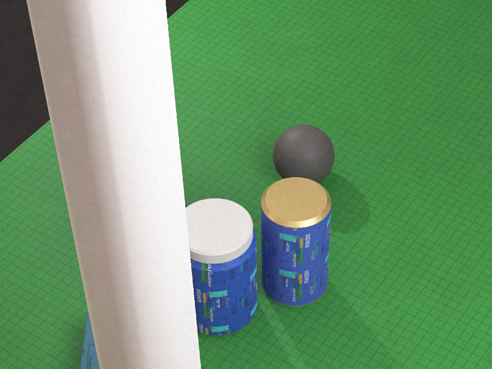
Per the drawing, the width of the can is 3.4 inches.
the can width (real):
3.4 inches
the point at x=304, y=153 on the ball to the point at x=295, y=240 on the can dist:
8.9 inches
